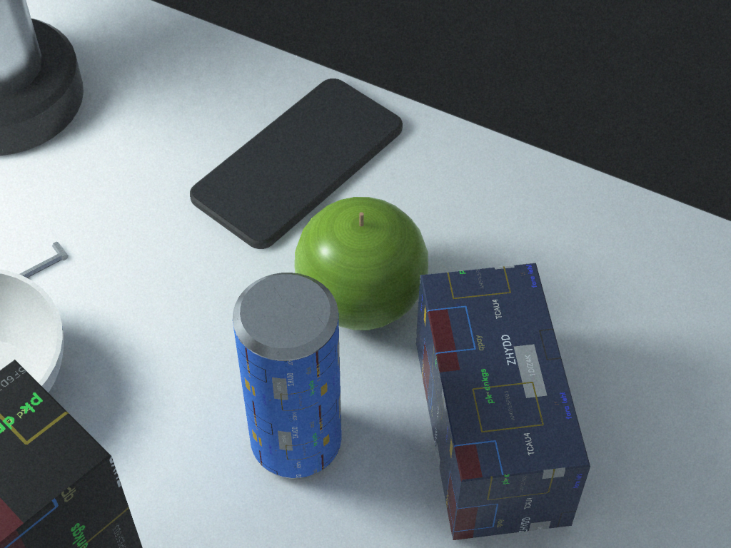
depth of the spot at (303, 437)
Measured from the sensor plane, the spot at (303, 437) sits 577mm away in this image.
577mm
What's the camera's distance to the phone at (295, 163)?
725mm
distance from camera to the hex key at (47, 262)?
686mm
